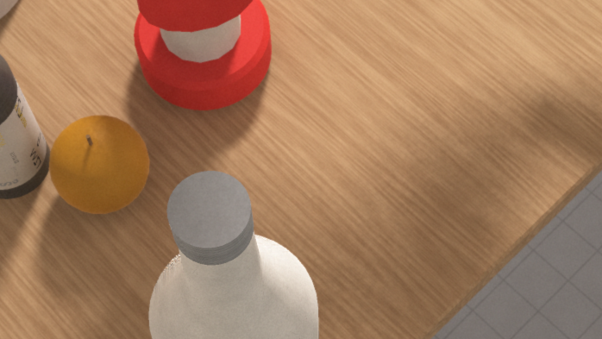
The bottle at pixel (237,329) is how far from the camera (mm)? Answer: 462
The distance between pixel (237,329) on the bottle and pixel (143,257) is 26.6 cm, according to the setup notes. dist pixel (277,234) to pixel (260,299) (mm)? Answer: 263
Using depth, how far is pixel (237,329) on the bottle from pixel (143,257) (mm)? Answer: 266
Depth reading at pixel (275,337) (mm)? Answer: 477
